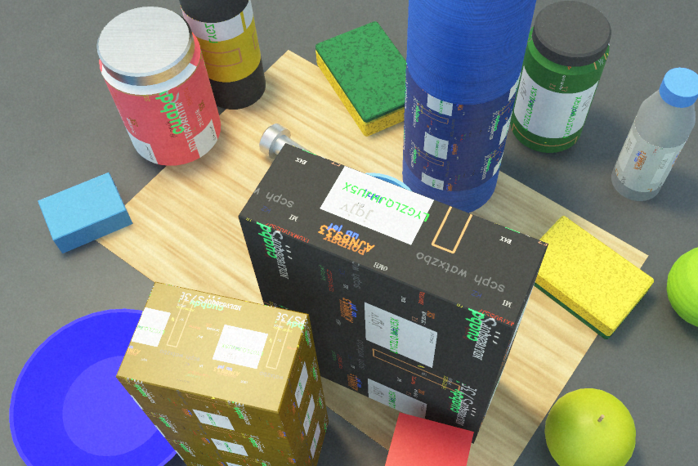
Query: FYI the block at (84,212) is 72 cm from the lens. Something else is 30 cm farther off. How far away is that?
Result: 102 cm.
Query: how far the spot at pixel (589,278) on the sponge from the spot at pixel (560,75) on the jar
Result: 17.1 cm.
